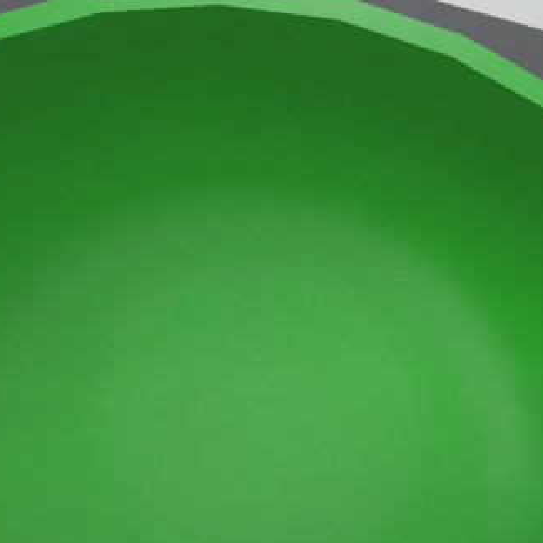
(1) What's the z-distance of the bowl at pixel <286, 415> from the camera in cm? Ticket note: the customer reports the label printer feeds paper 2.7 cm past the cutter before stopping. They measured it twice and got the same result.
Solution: 18.9 centimeters.
